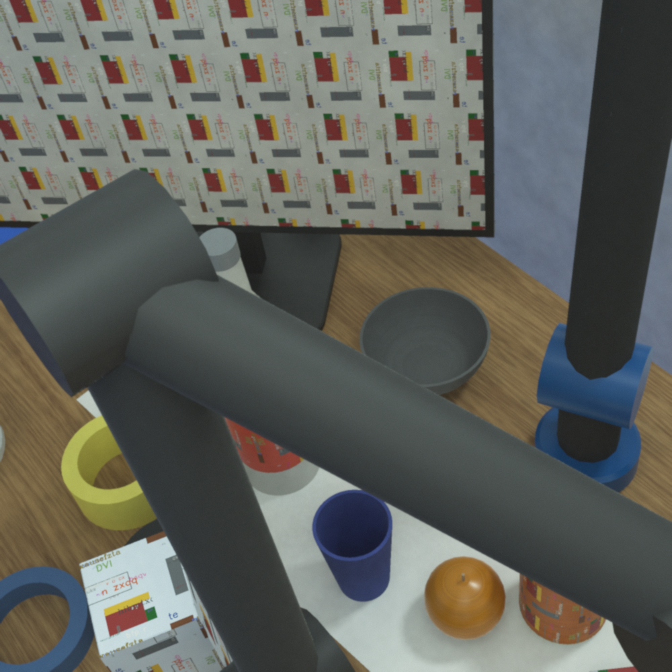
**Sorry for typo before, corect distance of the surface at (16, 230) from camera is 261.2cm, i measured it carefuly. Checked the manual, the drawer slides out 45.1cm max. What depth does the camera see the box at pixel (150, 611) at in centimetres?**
80.3cm

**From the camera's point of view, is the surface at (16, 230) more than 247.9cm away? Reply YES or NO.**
YES

